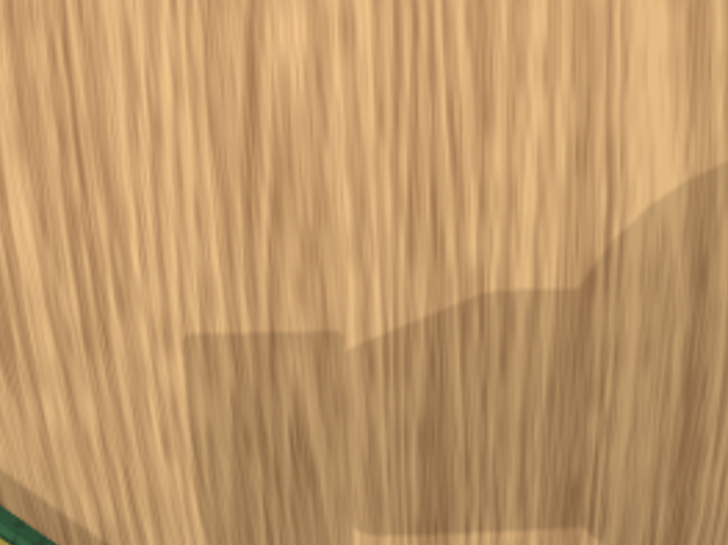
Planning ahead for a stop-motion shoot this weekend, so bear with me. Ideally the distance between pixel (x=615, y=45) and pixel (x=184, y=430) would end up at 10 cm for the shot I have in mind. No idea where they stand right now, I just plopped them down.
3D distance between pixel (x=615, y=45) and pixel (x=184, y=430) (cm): 8.6
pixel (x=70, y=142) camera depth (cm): 12
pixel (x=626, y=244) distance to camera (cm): 12.3
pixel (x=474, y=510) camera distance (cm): 13.8
